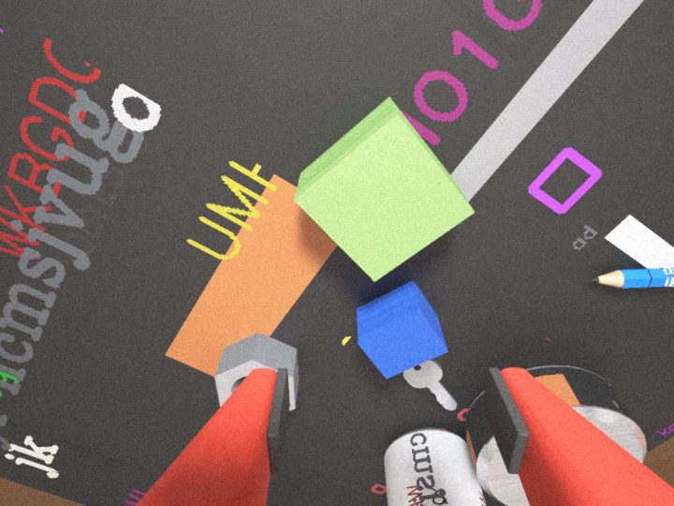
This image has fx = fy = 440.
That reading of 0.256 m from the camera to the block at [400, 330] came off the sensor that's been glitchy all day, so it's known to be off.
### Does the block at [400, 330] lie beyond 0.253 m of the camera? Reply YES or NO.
NO

